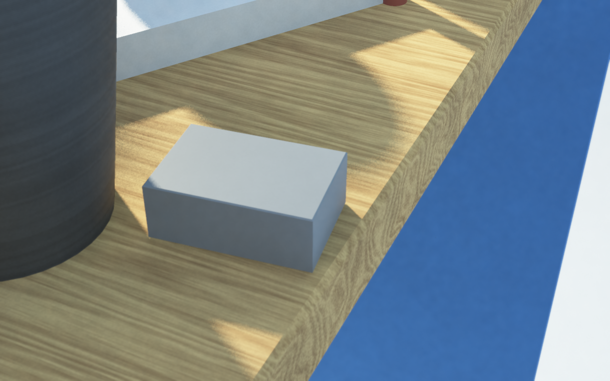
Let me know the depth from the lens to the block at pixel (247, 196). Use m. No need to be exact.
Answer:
0.25
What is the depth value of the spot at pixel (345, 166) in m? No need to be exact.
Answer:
0.26
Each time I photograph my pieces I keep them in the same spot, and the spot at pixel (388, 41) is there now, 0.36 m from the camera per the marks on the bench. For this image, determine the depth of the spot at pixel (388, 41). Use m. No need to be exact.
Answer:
0.36
